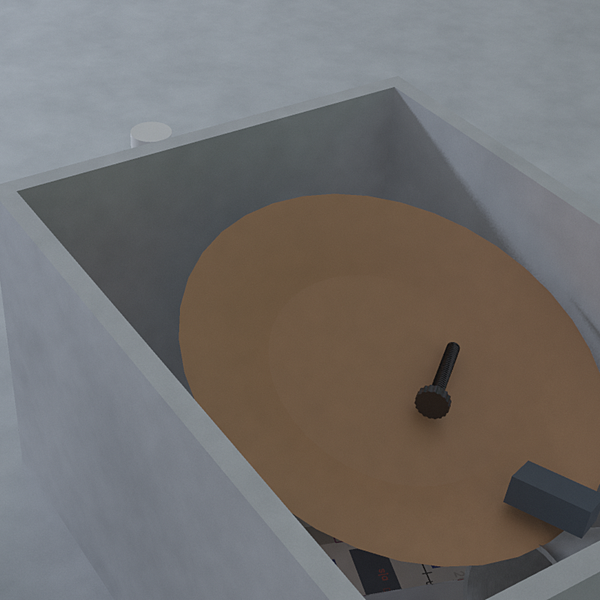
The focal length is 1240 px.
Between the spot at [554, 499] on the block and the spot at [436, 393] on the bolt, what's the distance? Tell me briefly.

3.3 inches

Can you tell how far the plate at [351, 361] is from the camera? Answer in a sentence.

The plate at [351, 361] sits about 27.2 inches away.

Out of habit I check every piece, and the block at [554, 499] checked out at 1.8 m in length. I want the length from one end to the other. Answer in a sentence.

1.8 m can't be right. It looks like about 1.8 inches.

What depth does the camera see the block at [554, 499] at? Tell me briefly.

Looks like 24.5 inches.

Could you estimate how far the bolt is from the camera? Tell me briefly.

Roughly 26.2 inches from the viewpoint.

